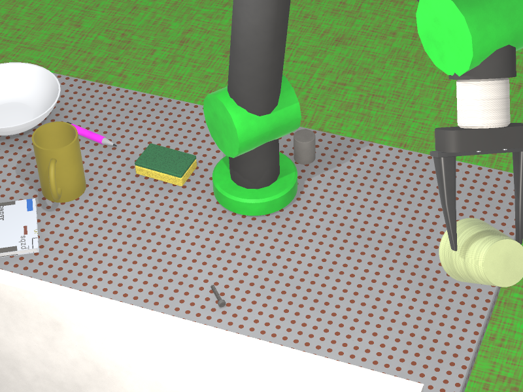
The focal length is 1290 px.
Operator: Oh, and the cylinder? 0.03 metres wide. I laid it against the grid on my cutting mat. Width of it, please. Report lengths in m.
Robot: 0.03 metres
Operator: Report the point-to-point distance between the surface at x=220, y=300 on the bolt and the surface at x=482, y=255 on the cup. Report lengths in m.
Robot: 0.44 metres
